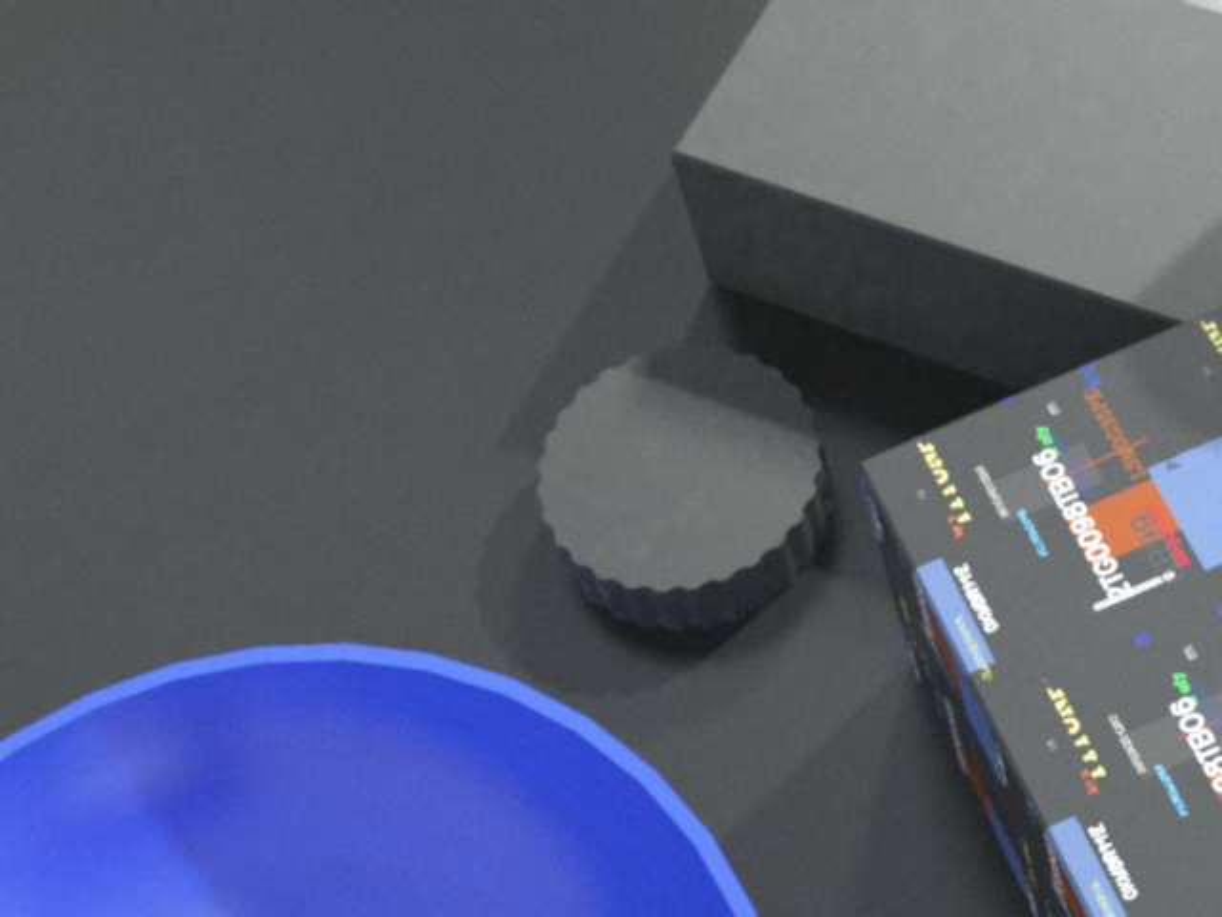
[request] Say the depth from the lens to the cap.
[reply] 0.591 m.
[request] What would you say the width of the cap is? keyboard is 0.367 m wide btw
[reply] 0.053 m.
